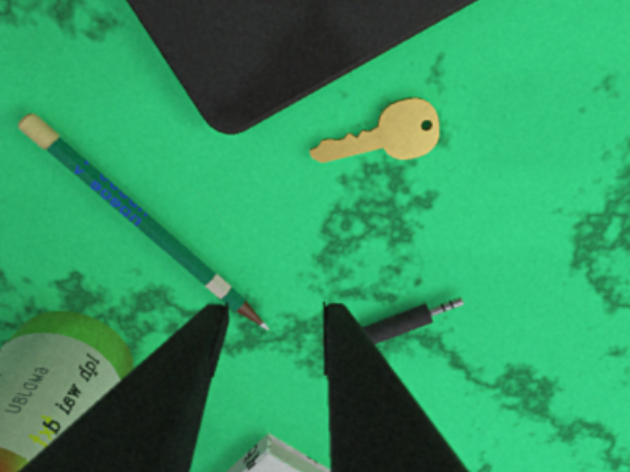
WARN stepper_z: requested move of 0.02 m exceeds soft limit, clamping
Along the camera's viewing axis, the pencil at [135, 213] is 0.19 m out.
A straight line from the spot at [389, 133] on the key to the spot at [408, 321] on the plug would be 0.08 m long.
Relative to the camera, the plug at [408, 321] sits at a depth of 0.21 m.
